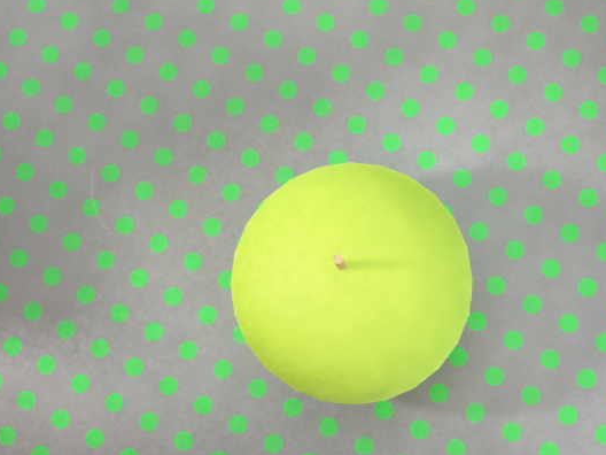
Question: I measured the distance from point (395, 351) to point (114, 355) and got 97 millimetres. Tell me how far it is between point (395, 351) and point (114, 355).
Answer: The answer is 97 millimetres.

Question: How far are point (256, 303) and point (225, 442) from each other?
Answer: Straight line: 61 millimetres.

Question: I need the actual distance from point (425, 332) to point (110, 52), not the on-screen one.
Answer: Straight line: 138 millimetres.

